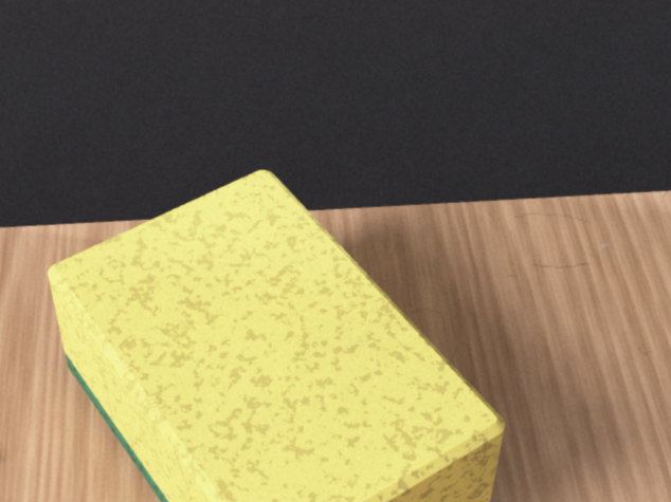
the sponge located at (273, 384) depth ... 30.6 cm
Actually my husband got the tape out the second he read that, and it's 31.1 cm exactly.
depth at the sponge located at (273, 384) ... 31.1 cm
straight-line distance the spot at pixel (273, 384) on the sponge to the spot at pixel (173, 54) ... 19.3 cm
